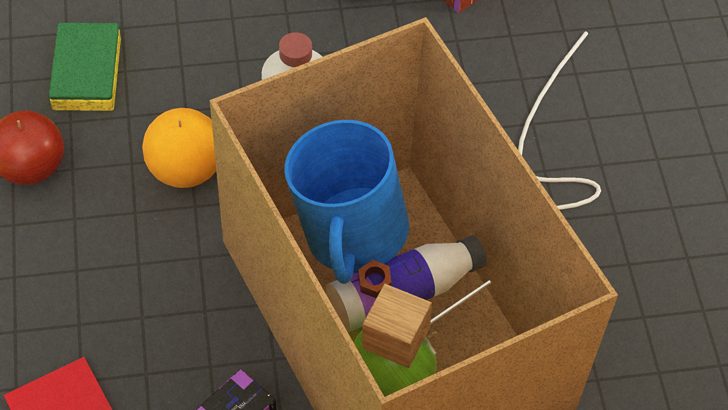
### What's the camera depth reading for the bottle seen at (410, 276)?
121.6 cm

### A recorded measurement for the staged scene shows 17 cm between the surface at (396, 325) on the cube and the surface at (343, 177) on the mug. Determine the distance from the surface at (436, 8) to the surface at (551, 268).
42.7 cm

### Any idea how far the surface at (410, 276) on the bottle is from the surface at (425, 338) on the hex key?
5.8 cm

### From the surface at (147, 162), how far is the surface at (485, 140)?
33.3 cm

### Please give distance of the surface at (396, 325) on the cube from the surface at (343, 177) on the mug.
17 cm

